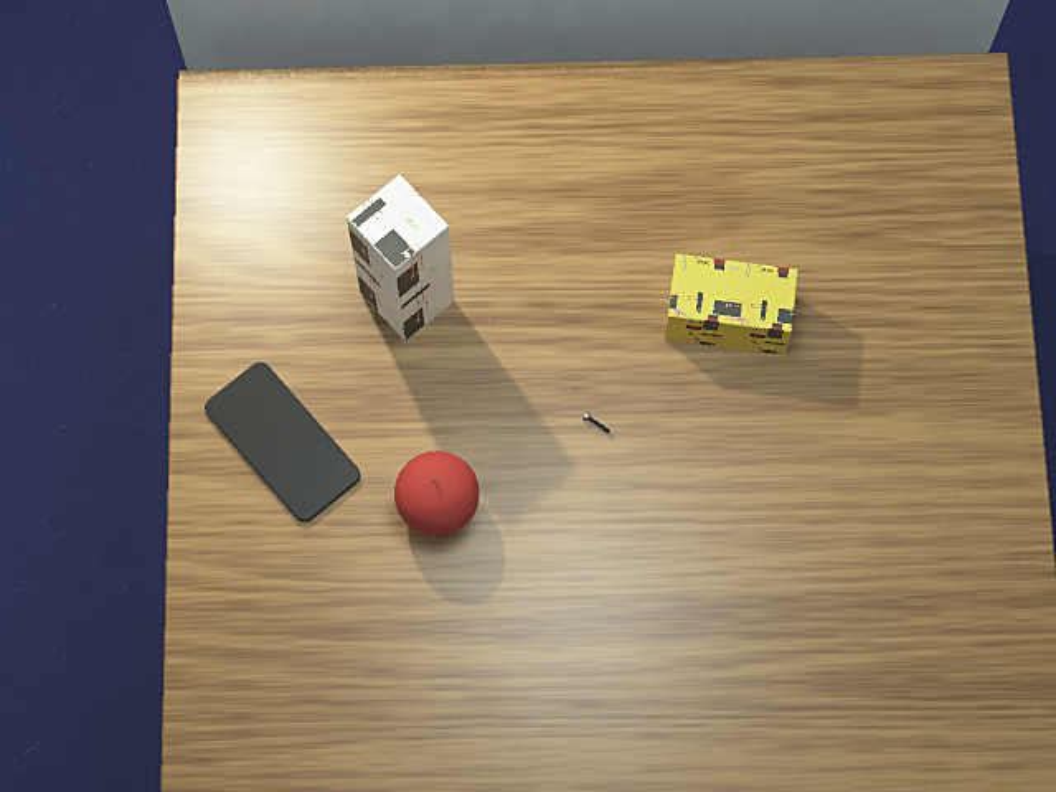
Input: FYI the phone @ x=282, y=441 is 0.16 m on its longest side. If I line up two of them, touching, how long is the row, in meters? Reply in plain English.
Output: It works out to 0.32 m.
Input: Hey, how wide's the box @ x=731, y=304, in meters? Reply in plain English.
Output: 0.12 m wide.
